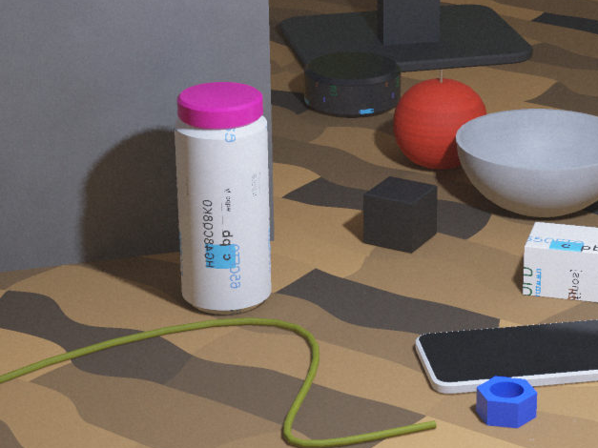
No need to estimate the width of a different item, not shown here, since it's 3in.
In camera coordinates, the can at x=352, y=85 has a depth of 64in.
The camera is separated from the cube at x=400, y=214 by 54in.
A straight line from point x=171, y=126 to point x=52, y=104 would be 3in long.
